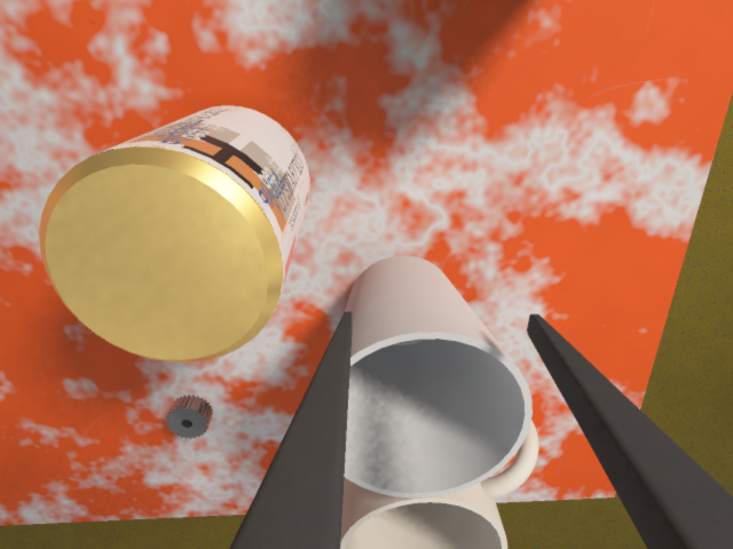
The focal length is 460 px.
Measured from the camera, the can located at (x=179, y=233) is 5 inches away.
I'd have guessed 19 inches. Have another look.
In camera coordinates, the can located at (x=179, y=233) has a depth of 5 inches.
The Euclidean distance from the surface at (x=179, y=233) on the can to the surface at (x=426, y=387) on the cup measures 6 inches.
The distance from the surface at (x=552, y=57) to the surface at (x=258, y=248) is 7 inches.
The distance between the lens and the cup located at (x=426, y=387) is 10 inches.
